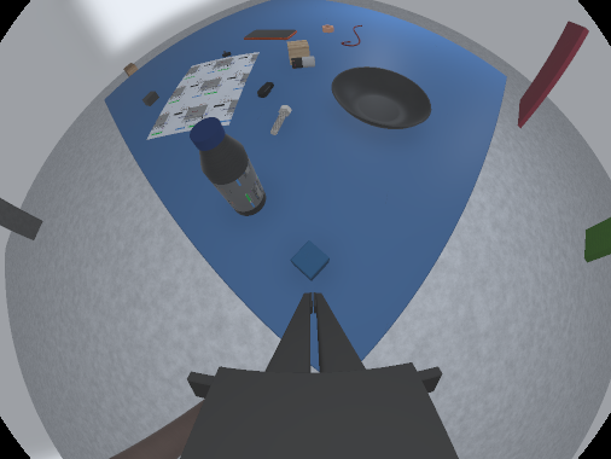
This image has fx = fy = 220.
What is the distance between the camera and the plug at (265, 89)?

36 centimetres.

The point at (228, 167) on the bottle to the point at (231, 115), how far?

23.9 centimetres.

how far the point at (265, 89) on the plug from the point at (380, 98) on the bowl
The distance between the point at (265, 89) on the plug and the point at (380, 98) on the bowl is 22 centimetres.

22 centimetres.

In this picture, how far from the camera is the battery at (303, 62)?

38.3 centimetres.

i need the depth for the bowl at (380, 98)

35.2 centimetres.

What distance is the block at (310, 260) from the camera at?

23.8 centimetres.

